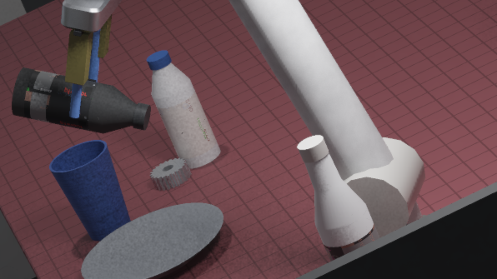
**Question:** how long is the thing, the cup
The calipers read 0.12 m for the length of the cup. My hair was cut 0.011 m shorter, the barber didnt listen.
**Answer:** 0.12 m

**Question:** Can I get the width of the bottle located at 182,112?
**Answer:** 0.05 m

